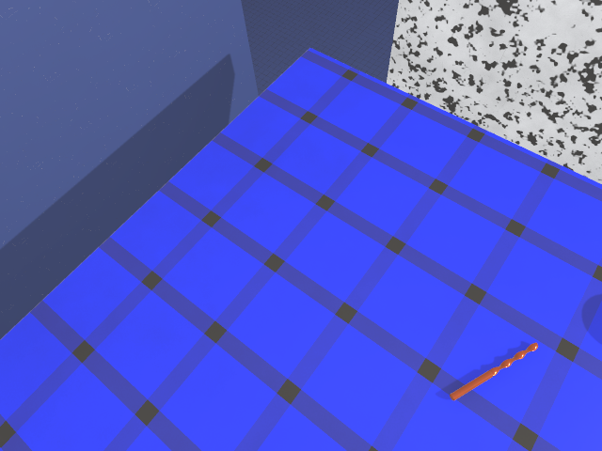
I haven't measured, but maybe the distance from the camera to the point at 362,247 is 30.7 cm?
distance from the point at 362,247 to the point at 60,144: 25.2 cm
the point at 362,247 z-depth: 29.9 cm
